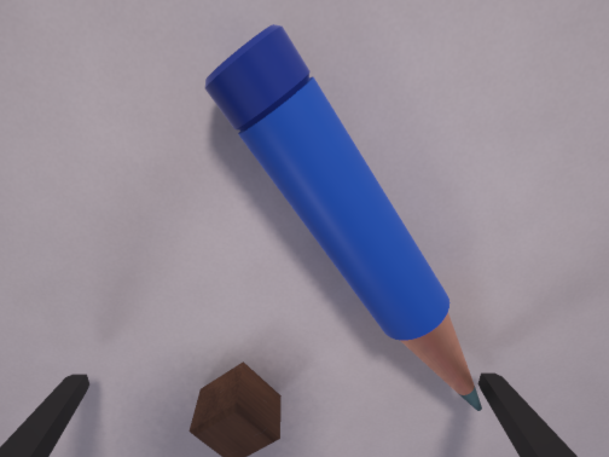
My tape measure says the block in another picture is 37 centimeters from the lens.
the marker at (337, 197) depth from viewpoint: 7 centimeters.
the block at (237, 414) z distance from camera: 9.1 centimeters.
